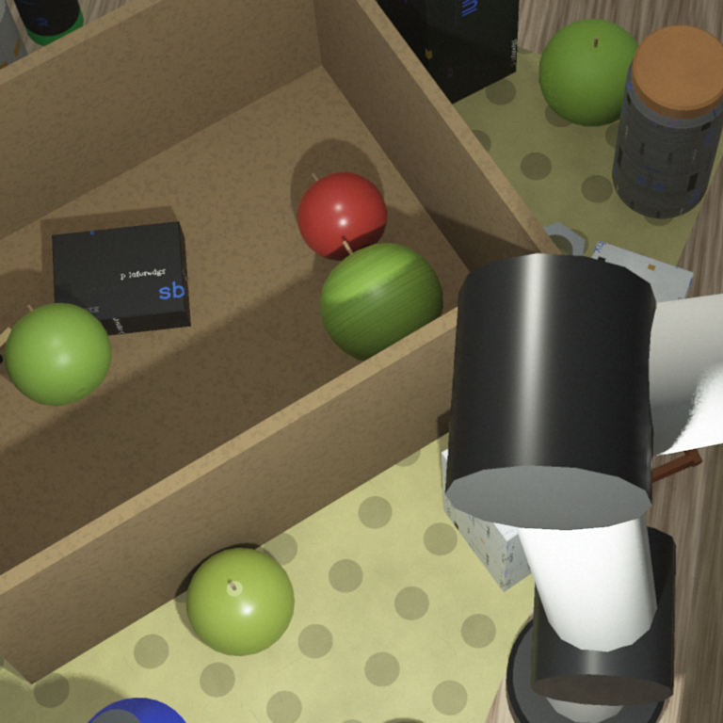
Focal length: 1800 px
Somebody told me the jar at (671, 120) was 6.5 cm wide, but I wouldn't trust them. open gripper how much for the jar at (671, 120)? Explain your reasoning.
Distance from the camera ≈ 117.5 cm
Edge pixels: (621, 111), (722, 131)
Size in the image = sqrt((722 - 621)^2 + (131 - 111)^2) = 103 px
Actual size = distance from the camera * size in the image / focal length = 117.5 * 103 / 1800 = 6.7 cm
